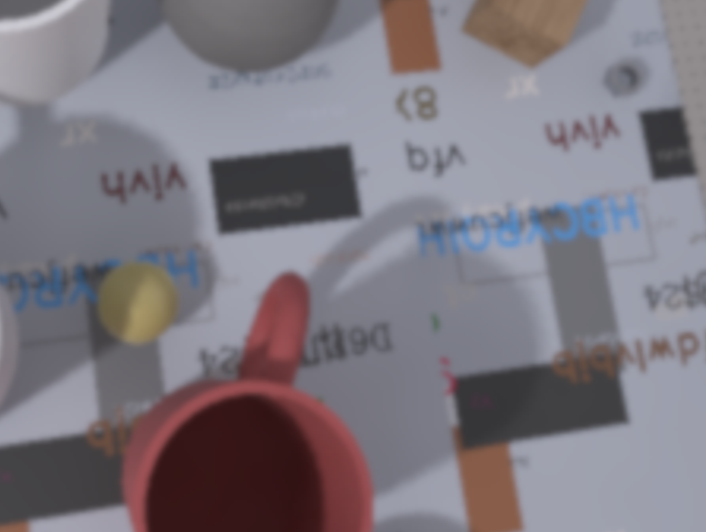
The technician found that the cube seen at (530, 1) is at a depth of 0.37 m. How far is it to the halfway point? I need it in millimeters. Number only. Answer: 185
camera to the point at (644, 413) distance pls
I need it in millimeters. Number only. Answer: 397
